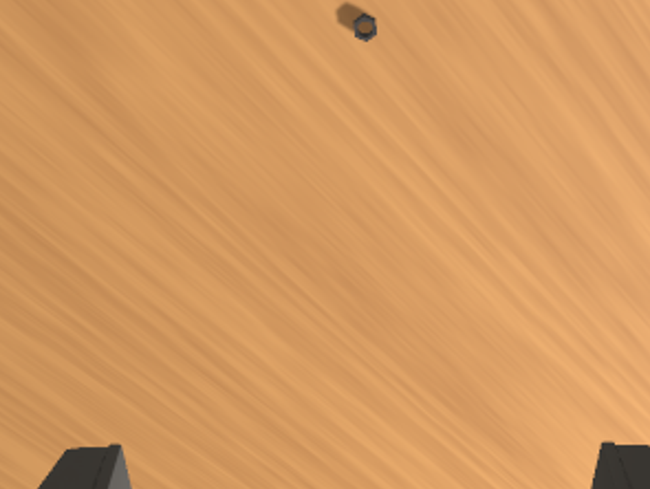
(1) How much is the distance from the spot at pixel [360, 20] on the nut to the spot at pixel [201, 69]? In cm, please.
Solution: 7.6 centimetres
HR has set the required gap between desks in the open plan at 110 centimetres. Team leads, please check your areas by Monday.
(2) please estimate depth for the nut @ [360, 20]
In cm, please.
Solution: 39.3 centimetres
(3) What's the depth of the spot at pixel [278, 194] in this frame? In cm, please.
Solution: 44.5 centimetres
